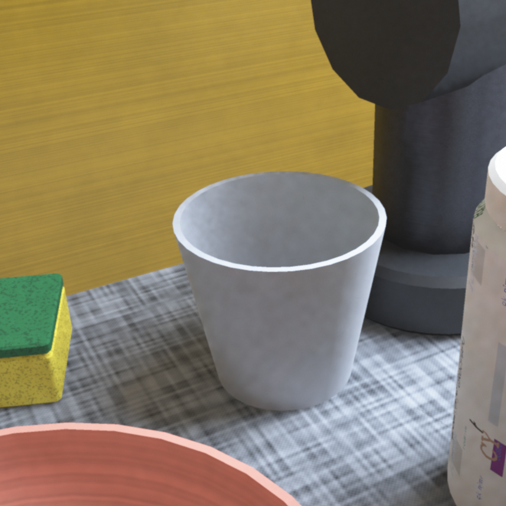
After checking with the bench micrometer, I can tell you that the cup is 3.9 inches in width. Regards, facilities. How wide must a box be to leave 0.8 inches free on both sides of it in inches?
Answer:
5.5 inches.
